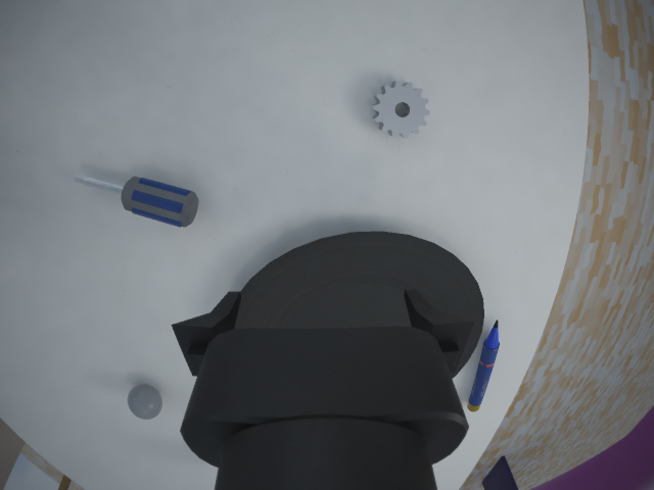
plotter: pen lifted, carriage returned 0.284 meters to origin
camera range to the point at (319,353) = 0.093 meters.
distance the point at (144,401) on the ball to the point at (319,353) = 0.273 meters.
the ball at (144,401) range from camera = 0.254 meters.
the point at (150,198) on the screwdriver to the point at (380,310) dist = 0.184 meters.
